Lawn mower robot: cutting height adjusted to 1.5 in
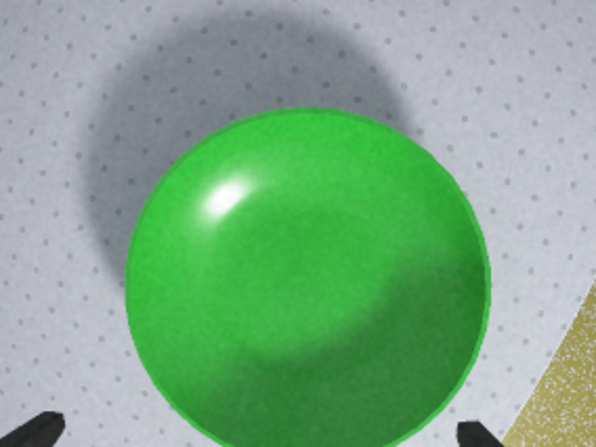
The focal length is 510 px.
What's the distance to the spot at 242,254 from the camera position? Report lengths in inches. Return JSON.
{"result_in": 10.6}
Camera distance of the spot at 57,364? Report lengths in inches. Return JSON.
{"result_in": 11.2}
